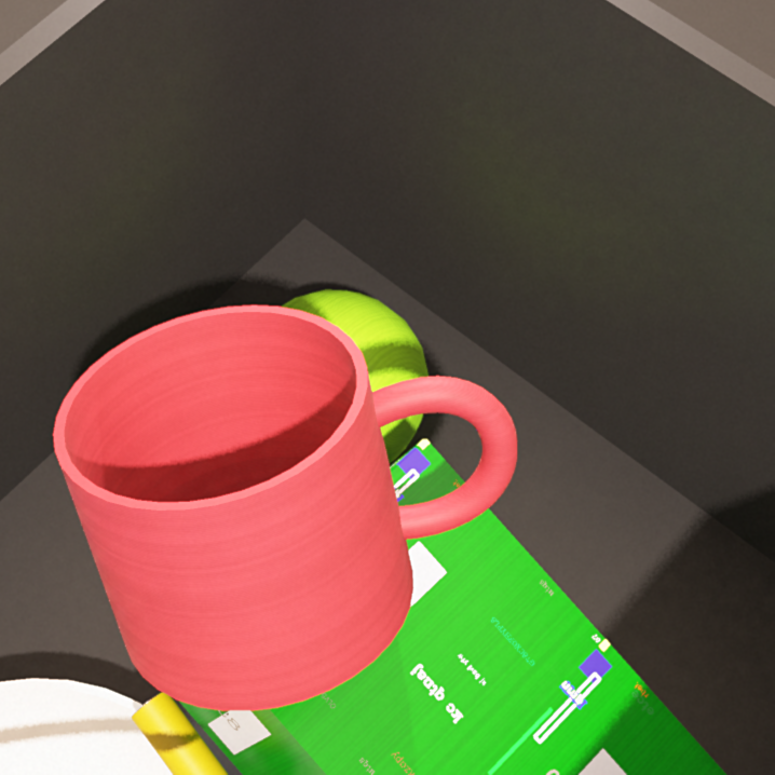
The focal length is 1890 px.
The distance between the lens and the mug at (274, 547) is 495 millimetres.
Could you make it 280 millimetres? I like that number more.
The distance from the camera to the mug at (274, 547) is 495 millimetres.
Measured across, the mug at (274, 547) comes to 121 millimetres.
